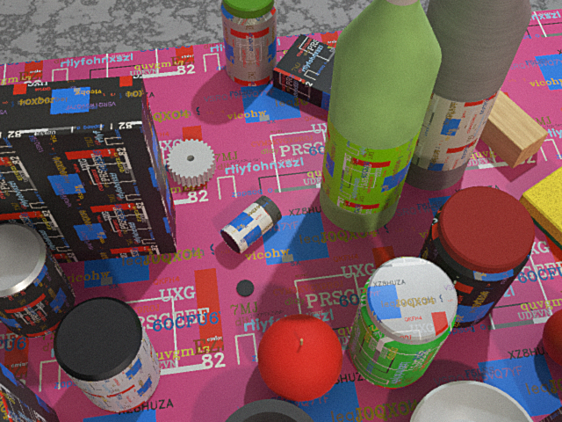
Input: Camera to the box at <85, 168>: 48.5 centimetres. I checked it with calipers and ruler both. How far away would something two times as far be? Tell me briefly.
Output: That would be 97 centimetres.
